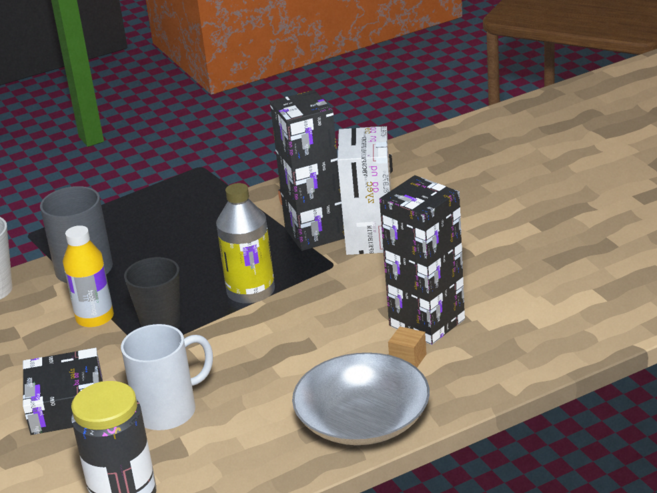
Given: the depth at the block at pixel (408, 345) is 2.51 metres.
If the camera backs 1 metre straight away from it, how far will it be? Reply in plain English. That would be 3.51 metres.
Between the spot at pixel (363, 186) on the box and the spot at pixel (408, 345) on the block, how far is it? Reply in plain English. The 3D distance between the spot at pixel (408, 345) on the block and the spot at pixel (363, 186) on the box comes to 0.39 metres.
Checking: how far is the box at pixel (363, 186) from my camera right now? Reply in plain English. The distance between the lens and the box at pixel (363, 186) is 2.77 metres.
